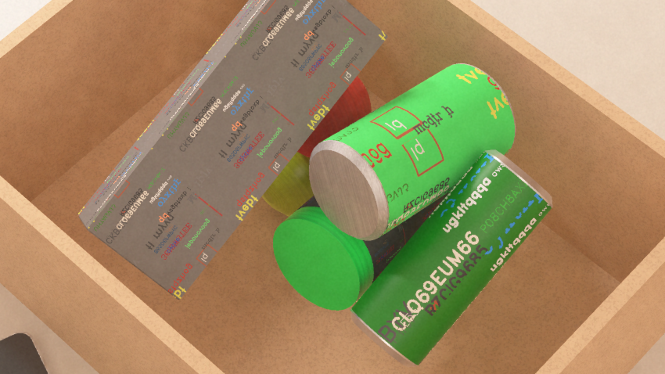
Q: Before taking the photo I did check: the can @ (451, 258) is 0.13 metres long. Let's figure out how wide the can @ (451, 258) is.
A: 0.051 metres wide.
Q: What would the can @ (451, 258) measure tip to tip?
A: It's 0.13 metres.
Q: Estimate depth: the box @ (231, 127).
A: The camera is 0.969 metres from the box @ (231, 127).
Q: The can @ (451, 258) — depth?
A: Depth: 0.956 metres.
